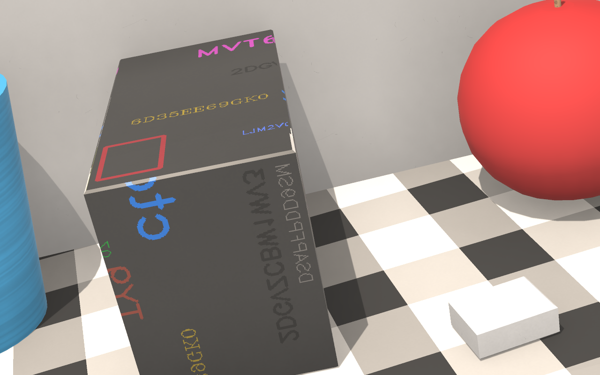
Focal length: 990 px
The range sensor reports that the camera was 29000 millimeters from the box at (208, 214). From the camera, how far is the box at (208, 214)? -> Roughly 294 millimeters. The 29000 millimeters figure must have the wrong number or unit.
